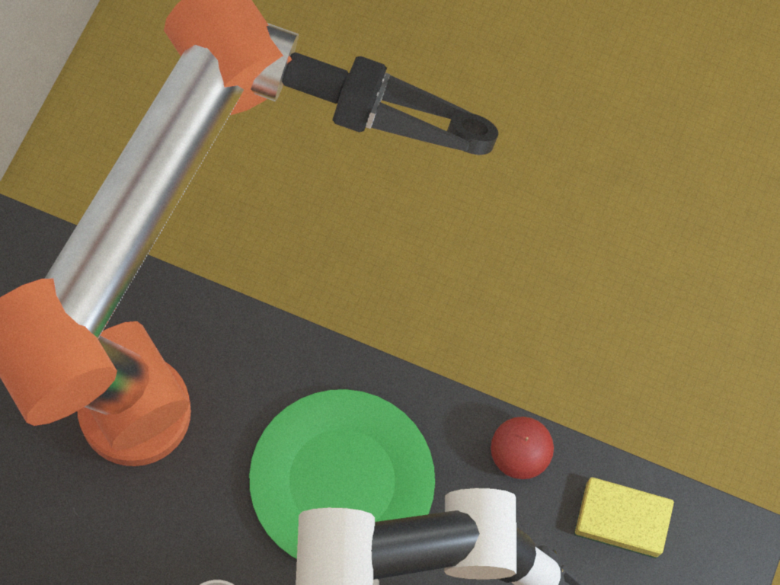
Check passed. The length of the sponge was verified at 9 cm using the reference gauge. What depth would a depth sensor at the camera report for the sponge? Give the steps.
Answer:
True size: about 9.0 cm (given)
Edge pixels: (580, 505), (667, 530)
Apparent size = sqrt((667 - 580)^2 + (530 - 505)^2) = 91 px
Focal length: about 1670 px
Depth = focal length * true size / apparent size = 1670 * 9.0 / 91 = 165.2 cm
